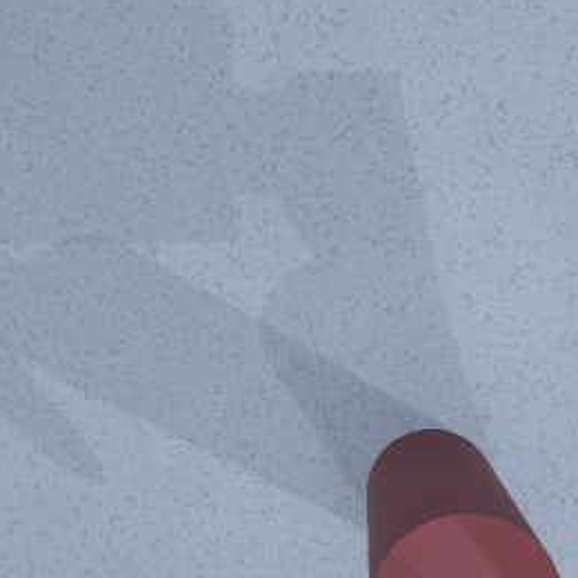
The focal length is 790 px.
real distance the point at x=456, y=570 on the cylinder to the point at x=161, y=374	100 mm
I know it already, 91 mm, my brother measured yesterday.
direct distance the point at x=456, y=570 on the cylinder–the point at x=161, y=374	91 mm
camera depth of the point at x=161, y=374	185 mm
